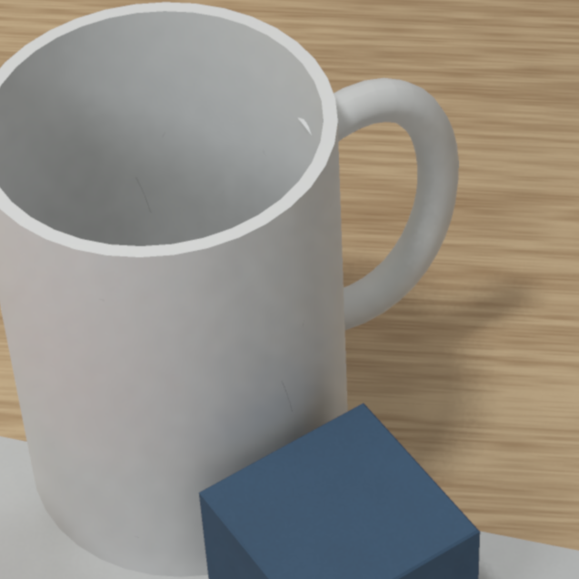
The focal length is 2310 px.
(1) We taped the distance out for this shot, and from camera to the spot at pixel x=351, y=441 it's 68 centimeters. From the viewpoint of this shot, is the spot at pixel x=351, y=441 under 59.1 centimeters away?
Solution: No
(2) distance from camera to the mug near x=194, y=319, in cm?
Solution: 63.4 centimeters
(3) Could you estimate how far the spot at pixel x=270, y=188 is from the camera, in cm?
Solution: 72 centimeters
